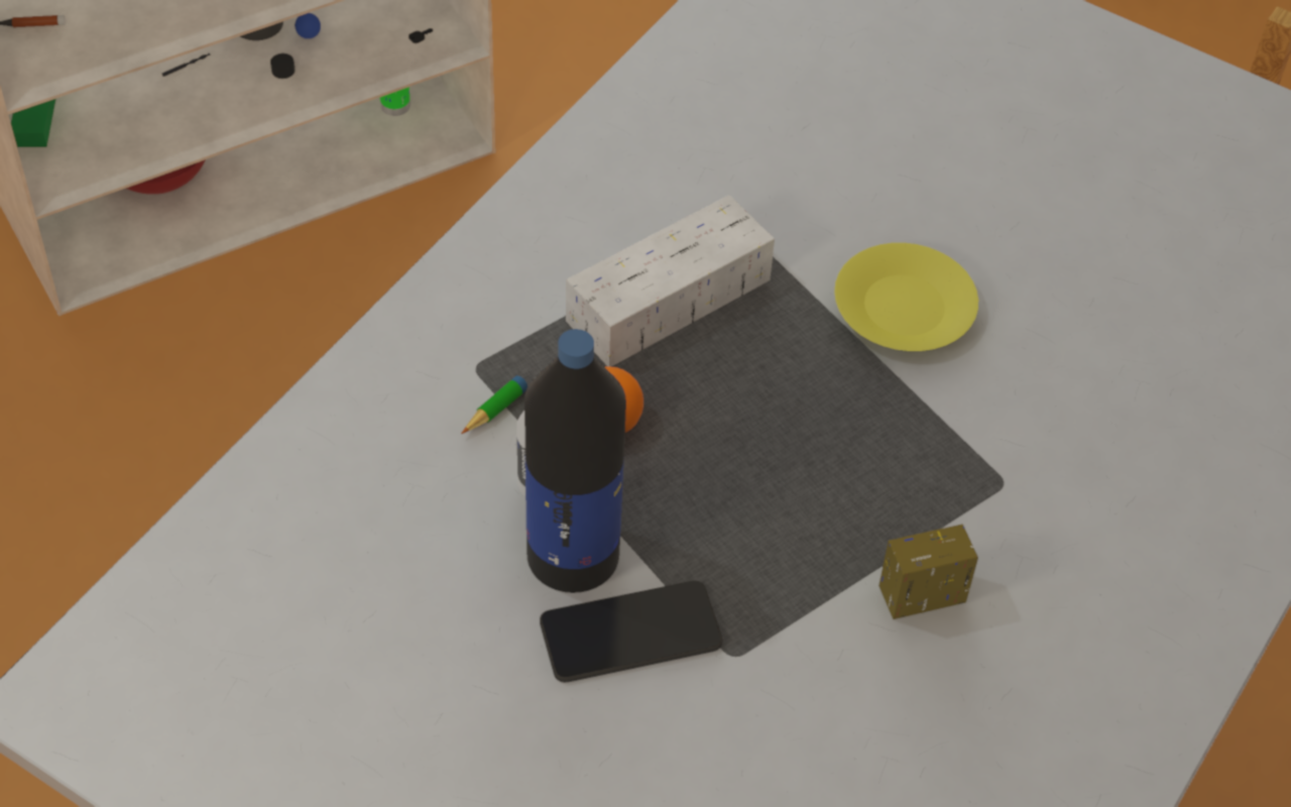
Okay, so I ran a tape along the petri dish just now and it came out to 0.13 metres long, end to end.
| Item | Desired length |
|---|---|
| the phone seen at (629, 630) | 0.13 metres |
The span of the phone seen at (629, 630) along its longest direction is 0.16 metres.
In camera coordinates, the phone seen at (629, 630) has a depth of 1.97 metres.
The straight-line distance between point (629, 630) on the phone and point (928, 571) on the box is 0.28 metres.
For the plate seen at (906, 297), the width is 0.15 metres.
